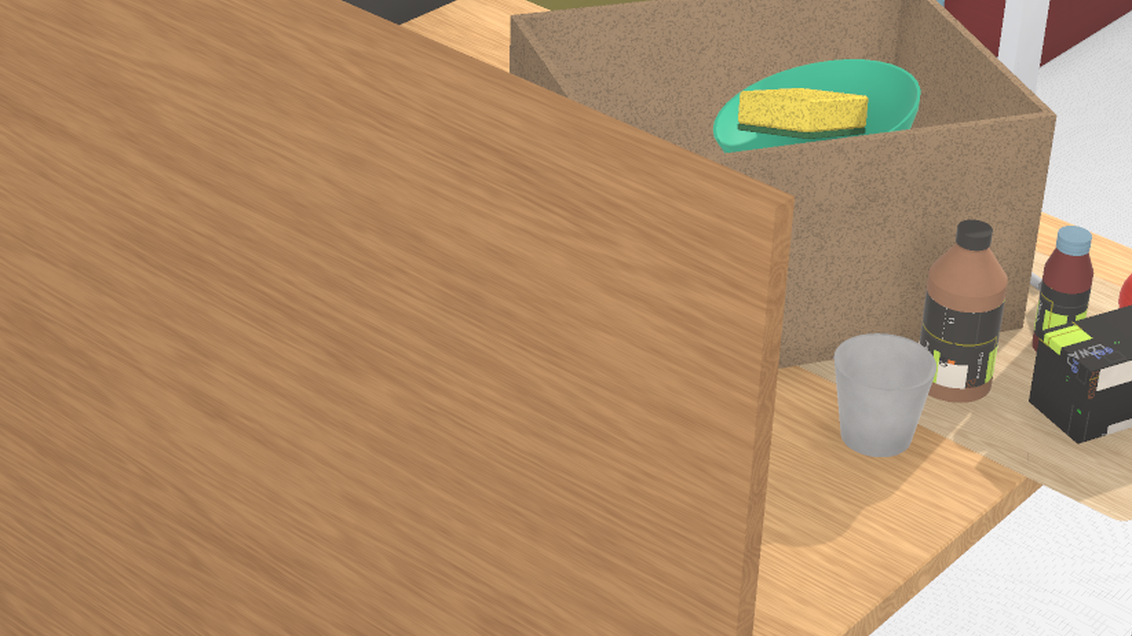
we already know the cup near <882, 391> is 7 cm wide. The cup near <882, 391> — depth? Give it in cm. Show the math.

Actual size ≈ 7.0 cm (your figure)
Edges: (837, 395), (927, 395)
Size in pixels = 927 − 837 = 90 px
Focal length ≈ 2330 px
Distance = focal length × actual size ÷ size in pixels = 2330 × 7.0 ÷ 90 = 181.2 cm
